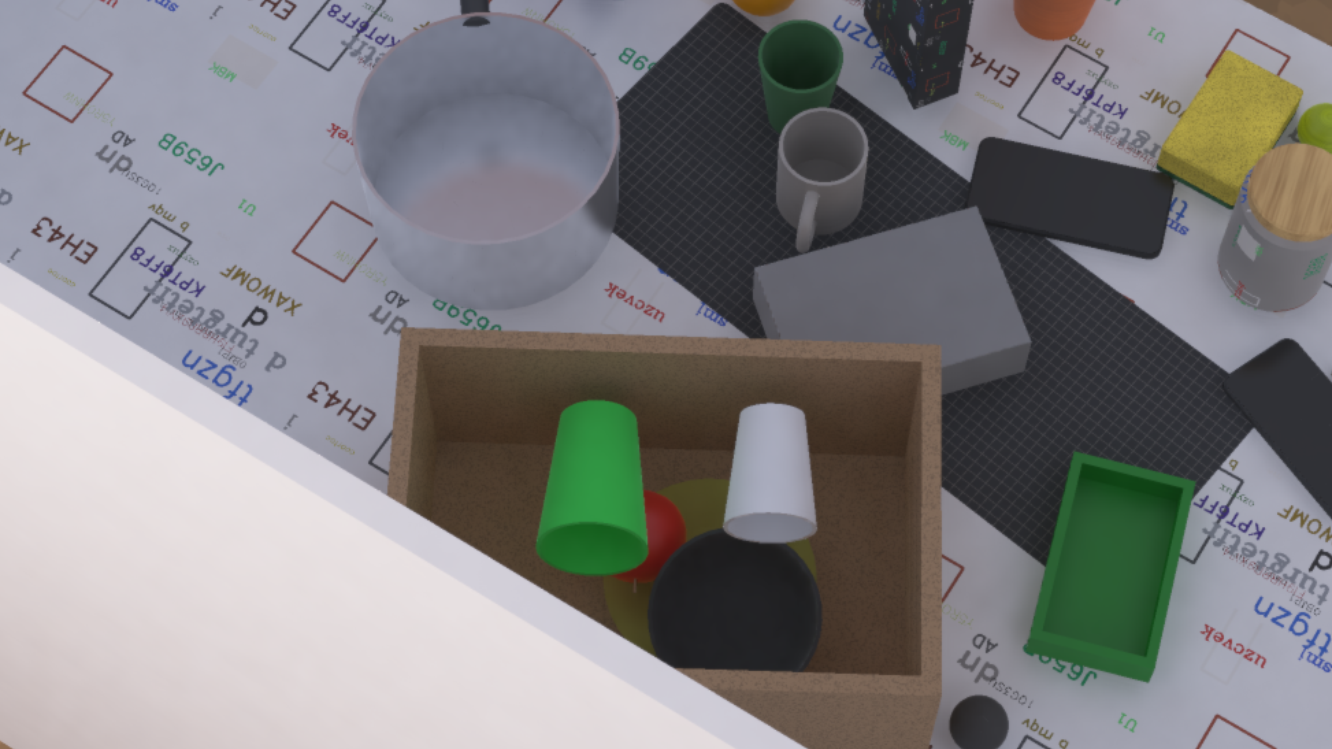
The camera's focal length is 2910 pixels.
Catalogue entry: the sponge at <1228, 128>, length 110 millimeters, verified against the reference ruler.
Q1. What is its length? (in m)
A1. 0.11 m.

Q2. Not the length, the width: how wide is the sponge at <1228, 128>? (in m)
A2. 0.07 m

